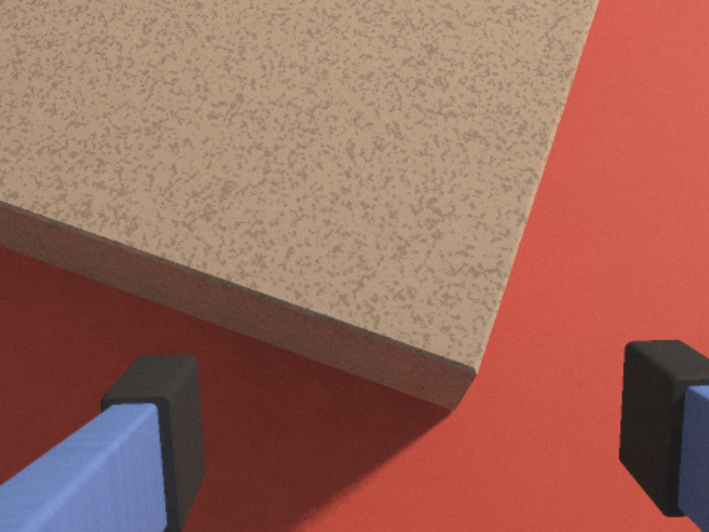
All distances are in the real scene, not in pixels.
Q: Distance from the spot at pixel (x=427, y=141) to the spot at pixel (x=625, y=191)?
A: about 3.3 inches
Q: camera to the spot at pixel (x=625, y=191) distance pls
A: about 7.4 inches
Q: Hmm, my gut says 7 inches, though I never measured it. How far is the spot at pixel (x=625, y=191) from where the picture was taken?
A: about 7.4 inches
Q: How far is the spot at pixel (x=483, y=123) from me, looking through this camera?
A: about 5.1 inches
